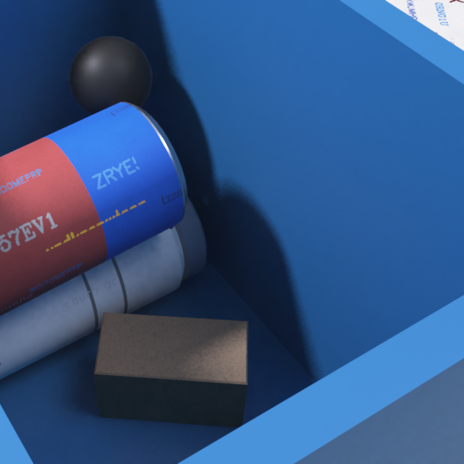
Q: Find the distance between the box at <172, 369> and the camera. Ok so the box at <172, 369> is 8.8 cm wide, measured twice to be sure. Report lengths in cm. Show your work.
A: True span ≈ 8.8 cm (your figure)
Opposite edges: (95, 365), (247, 374)
Span in pixels = √((247 - 95)² + (374 - 365)²) = 152 px
Focal length ≈ 810 px
Distance from the camera = focal length × true span / span in pixels = 810 × 8.8 / 152 = 46.9 cm
